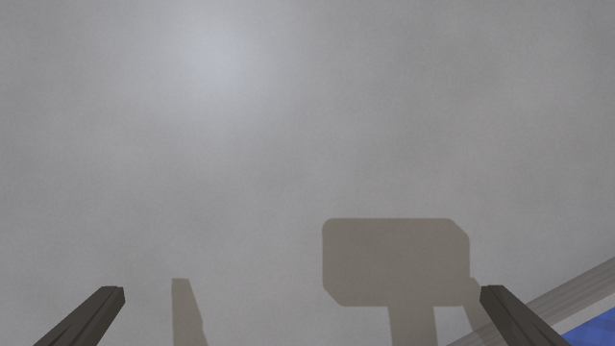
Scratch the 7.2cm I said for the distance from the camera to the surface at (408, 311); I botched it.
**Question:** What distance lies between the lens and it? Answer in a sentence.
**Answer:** The distance between the lens and the surface at (408, 311) is 14.4cm.

